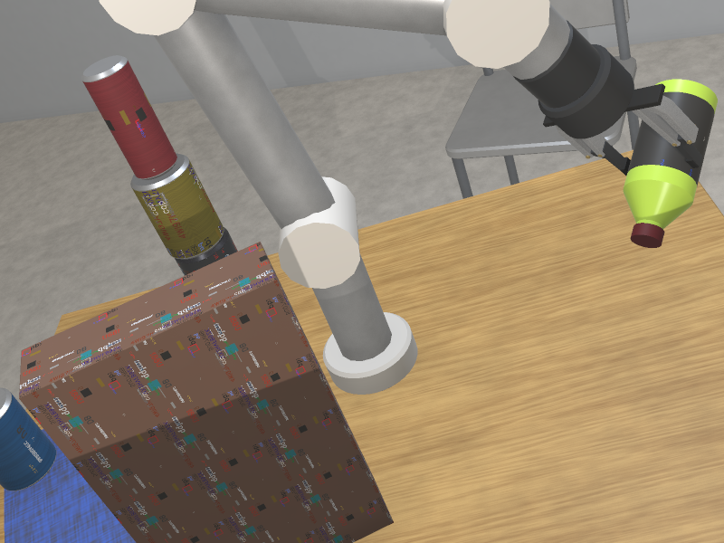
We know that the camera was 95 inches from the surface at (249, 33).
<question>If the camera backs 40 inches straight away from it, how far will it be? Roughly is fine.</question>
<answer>Going by the figure you gave, it's 135 inches.</answer>
